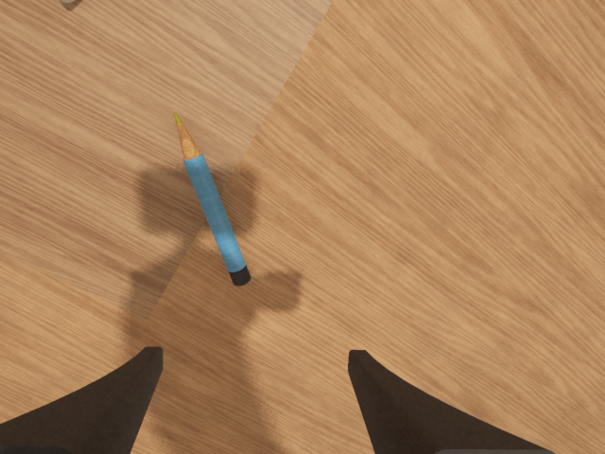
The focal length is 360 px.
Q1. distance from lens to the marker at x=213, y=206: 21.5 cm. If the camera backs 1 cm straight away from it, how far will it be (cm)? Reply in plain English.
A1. It works out to 22.5 cm.

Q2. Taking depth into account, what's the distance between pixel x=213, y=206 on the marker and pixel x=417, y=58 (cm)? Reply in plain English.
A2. I get 14.7 cm.

